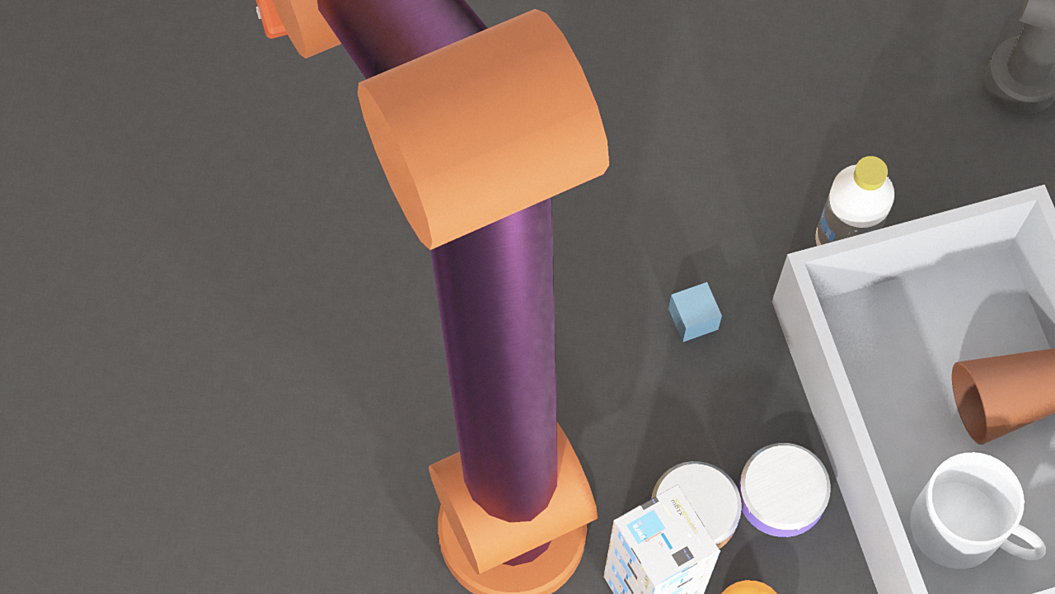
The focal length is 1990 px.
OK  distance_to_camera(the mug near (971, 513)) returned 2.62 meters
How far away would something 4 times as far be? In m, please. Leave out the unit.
10.48
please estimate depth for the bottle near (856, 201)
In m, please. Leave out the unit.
2.6
